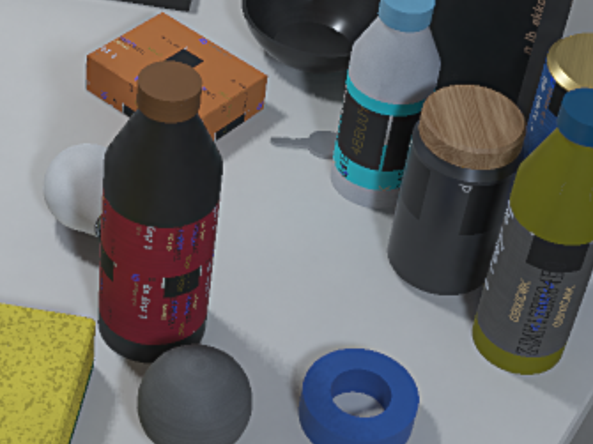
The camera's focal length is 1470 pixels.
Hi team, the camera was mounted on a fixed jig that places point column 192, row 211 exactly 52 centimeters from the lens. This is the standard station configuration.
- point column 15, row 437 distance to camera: 51 centimeters
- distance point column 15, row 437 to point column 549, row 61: 26 centimeters
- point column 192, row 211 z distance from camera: 52 centimeters
